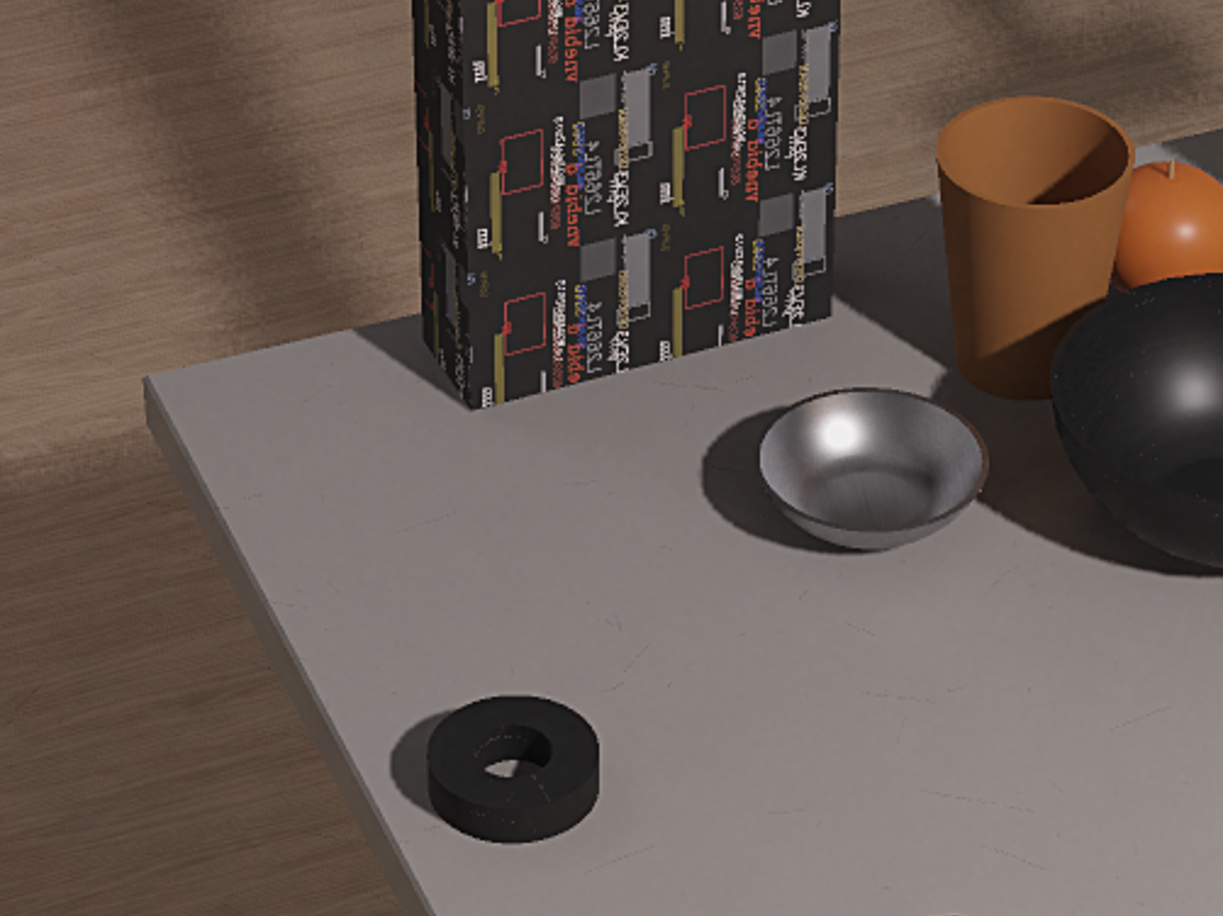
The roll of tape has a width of 0.07 m.
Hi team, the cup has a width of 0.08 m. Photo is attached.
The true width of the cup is 0.08 m.
